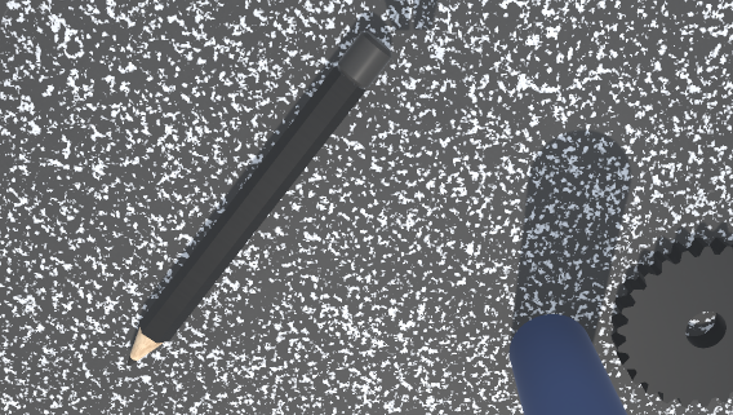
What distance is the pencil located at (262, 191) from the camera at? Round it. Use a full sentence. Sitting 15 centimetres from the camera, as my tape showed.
The range from the camera to the pencil located at (262, 191) is 15 centimetres.
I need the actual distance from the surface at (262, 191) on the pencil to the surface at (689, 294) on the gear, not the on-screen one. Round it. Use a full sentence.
The vector from the surface at (262, 191) on the pencil to the surface at (689, 294) on the gear has a length of 9 centimetres.
